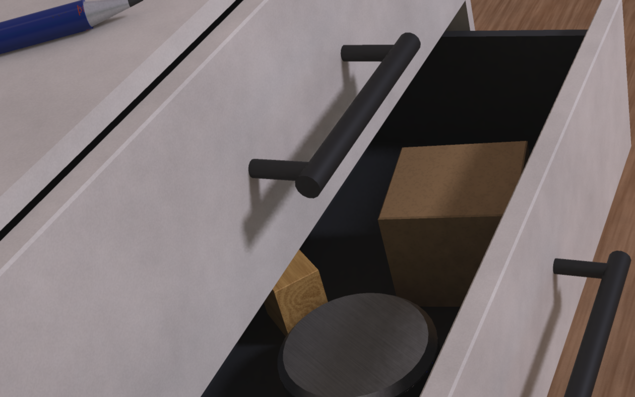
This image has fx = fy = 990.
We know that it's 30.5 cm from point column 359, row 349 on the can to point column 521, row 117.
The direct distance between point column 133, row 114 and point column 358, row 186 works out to 45.7 cm.
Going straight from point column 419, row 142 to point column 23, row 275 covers 58.6 cm.
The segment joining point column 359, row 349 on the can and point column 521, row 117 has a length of 30.5 cm.
